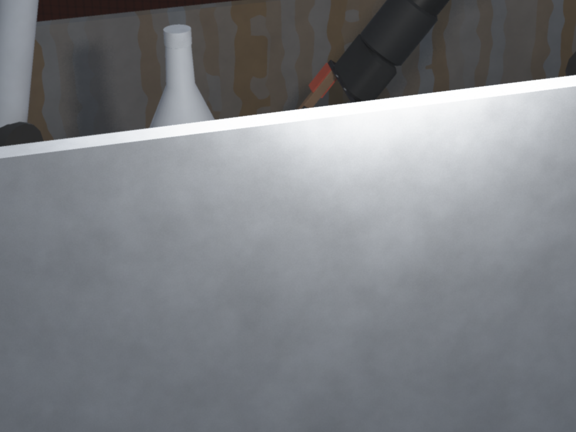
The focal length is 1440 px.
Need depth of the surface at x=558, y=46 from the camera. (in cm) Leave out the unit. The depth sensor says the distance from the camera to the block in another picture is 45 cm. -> 224
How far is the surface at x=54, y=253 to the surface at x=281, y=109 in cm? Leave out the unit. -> 117.7
